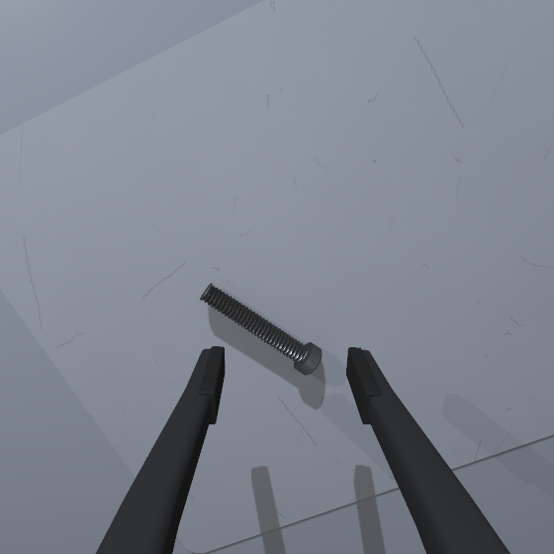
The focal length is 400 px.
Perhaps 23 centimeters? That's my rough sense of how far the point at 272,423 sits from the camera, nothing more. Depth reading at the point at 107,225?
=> Roughly 22.3 centimeters.
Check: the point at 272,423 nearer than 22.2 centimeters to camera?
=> No.
